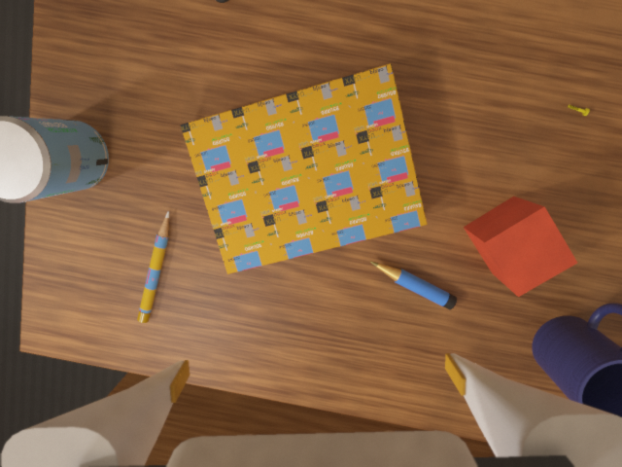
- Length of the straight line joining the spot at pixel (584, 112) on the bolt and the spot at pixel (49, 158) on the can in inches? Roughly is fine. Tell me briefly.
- Roughly 20 inches.
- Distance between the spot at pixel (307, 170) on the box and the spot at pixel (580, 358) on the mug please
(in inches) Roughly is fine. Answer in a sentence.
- The distance is about 12 inches.
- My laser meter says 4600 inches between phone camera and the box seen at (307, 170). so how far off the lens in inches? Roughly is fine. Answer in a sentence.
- It looks closer to 17 inches, so I'd double-check that 4600 inches.
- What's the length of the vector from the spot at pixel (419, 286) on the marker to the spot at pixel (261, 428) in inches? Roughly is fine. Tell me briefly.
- roughly 21 inches
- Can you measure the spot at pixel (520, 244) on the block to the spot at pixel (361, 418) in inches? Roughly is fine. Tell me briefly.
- Roughly 26 inches in a straight line.
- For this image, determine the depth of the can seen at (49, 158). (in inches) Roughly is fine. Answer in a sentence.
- That's 15 inches.
